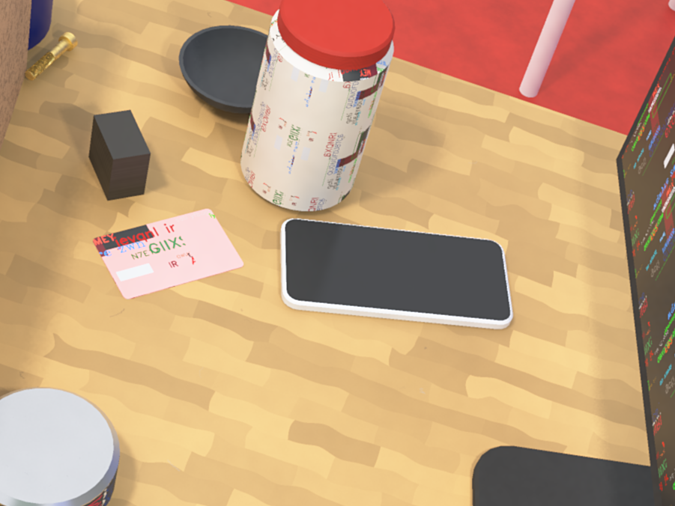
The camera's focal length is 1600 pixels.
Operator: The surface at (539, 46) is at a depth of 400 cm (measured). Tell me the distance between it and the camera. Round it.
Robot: 400 cm
